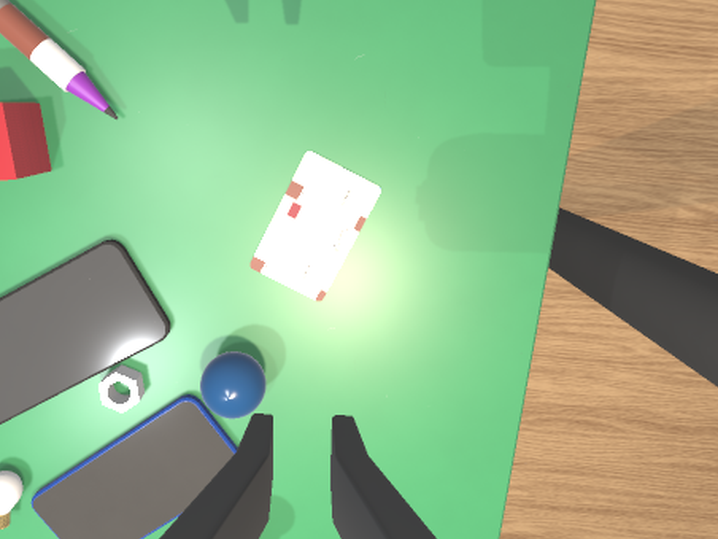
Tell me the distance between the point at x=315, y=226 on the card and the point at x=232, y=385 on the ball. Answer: 4.4 inches
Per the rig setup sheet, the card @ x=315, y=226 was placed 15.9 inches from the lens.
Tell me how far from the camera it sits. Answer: 15.9 inches
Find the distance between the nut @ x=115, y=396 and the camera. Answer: 16.5 inches
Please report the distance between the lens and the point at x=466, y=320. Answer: 16.8 inches
